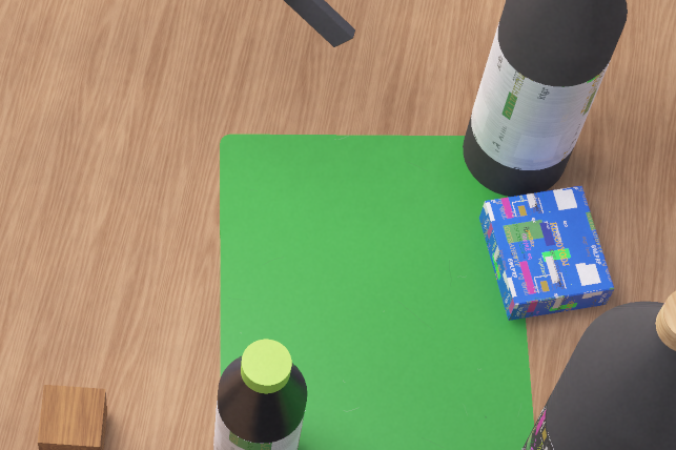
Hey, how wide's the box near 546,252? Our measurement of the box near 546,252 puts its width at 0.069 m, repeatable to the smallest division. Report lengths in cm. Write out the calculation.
Real size ≈ 6.9 cm, as given
There's nothing to calculate: the width is 6.9 cm.
